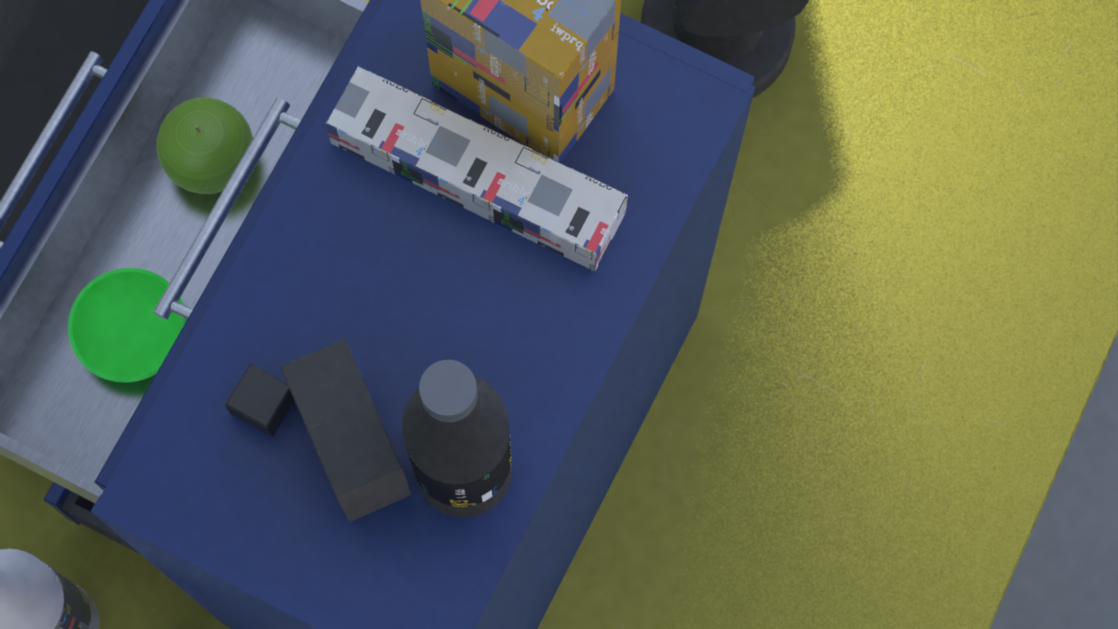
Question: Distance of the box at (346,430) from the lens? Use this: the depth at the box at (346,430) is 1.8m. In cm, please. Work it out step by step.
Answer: Distance ≈ 180.0 cm (given)
There's nothing to calculate: the depth is 180.0 cm.
